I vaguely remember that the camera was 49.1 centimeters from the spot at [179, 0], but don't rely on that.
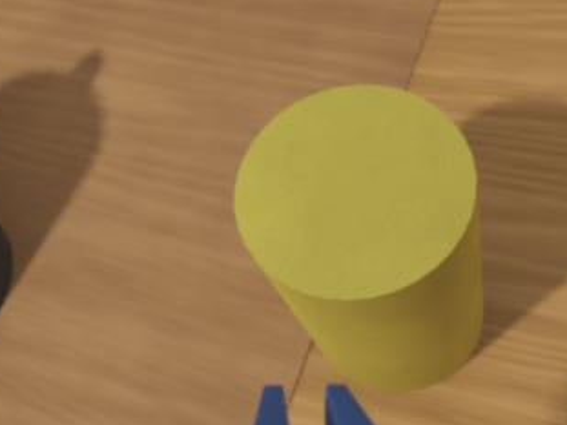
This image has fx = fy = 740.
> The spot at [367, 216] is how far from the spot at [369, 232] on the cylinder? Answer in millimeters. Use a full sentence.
The segment joining the spot at [369, 232] on the cylinder and the spot at [367, 216] has a length of 4 millimetres.
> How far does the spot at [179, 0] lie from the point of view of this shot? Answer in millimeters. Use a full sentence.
The z-distance from the camera to the spot at [179, 0] is 326 millimetres.
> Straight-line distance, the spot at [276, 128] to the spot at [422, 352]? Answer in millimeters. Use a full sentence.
Between the spot at [276, 128] and the spot at [422, 352], the distance is 70 millimetres.
